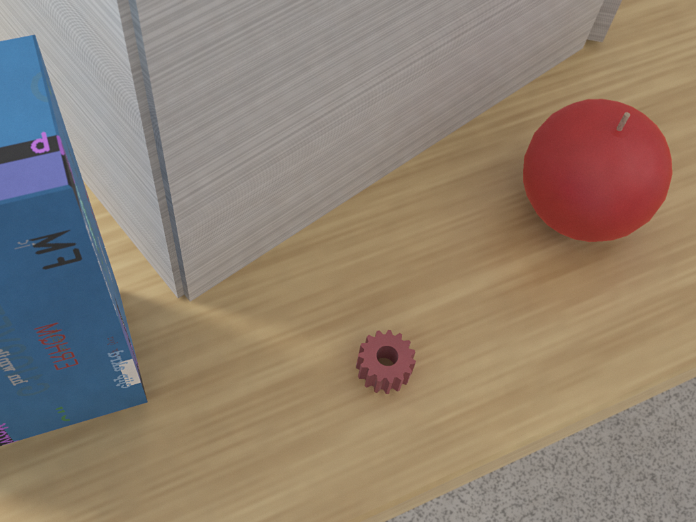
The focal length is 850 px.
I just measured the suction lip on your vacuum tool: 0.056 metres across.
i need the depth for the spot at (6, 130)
Approx. 0.234 metres.
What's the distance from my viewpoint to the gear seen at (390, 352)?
Approx. 0.38 metres.
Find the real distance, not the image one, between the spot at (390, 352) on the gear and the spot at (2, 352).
Approx. 0.166 metres.
